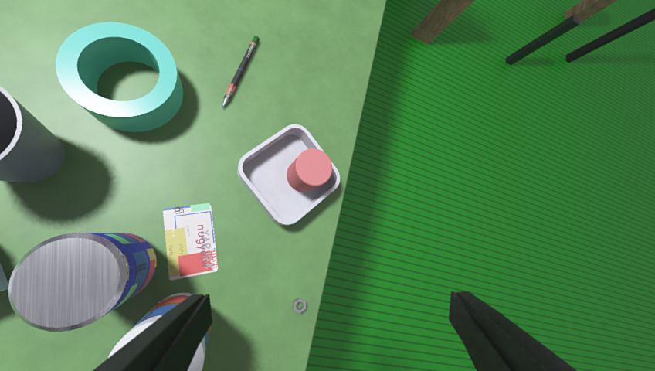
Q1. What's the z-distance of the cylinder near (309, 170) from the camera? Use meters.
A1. About 0.343 m.

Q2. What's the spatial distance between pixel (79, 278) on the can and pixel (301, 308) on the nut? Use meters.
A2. Roughly 0.239 m.

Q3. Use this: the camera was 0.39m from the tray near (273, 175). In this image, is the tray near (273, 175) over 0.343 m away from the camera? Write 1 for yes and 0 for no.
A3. 1

